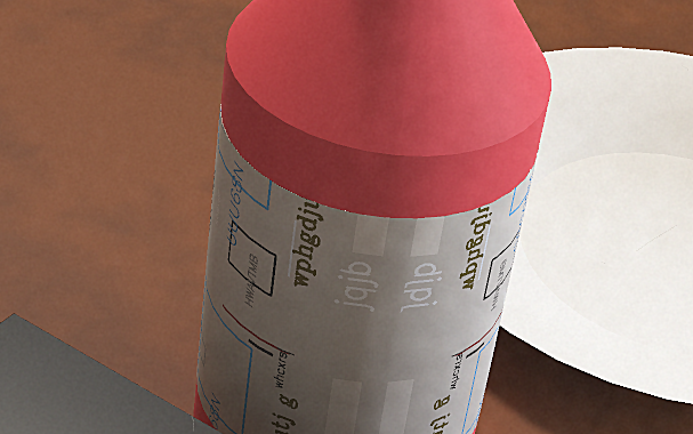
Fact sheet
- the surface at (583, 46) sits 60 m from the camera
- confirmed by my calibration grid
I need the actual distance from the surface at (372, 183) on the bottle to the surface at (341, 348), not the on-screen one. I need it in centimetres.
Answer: 4 cm
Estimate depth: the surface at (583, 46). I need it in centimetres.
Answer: It looks closer to 60 cm, so I'd double-check that 60 m.
